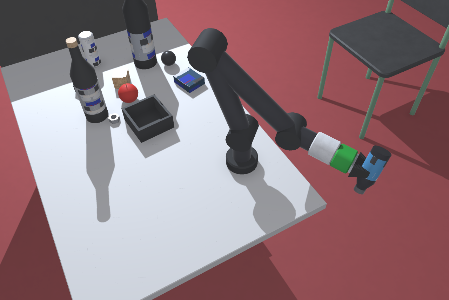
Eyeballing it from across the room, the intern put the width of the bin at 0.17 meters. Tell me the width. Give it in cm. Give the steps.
Depth ≈ 133.5 cm
Endpoints: (129, 126), (166, 108)
Span in pixels = sqrt((166 - 129)^2 + (126 - 108)^2) = 41 px
Focal length ≈ 410 px
True span = depth * span in pixels / focal length = 133.5 * 41 / 410 = 13.3 cm
